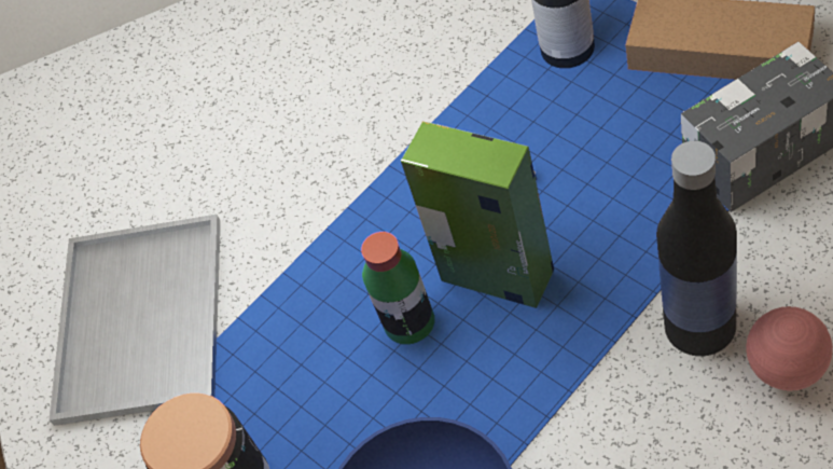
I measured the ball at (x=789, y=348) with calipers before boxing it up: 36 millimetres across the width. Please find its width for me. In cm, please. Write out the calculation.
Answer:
Actual span: about 3.6 cm (your figure)
No estimate is needed, so the answer is 3.6 cm.
